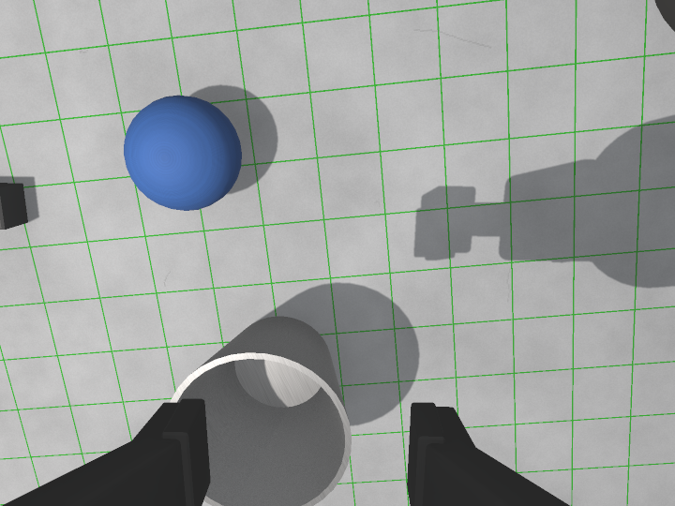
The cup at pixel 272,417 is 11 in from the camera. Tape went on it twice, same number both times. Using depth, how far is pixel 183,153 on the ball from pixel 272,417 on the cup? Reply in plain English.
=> From pixel 183,153 on the ball to pixel 272,417 on the cup it is 5.9 in.
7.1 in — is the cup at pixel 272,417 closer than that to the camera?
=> No.
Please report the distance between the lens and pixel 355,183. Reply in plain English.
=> The camera sees pixel 355,183 at a depth of 10.2 in.
